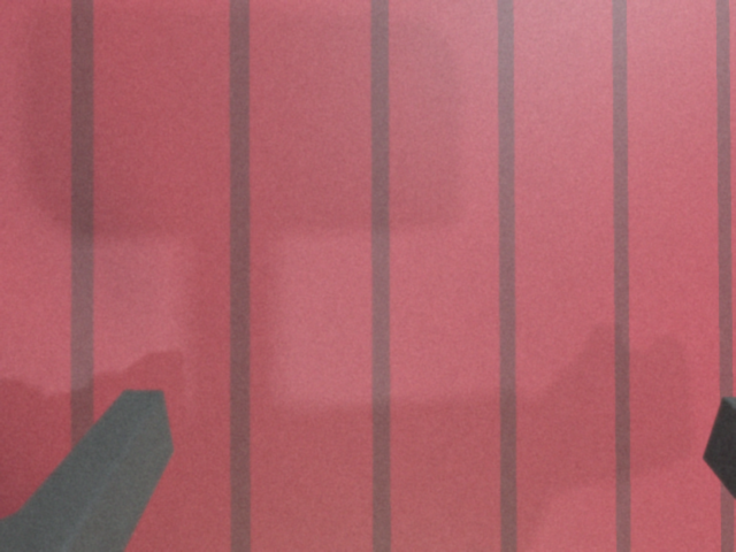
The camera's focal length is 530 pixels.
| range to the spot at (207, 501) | 0.09 m |
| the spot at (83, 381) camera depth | 0.09 m |
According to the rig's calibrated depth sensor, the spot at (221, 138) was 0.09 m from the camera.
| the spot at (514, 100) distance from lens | 0.1 m |
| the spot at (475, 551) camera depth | 0.1 m |
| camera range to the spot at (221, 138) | 0.09 m |
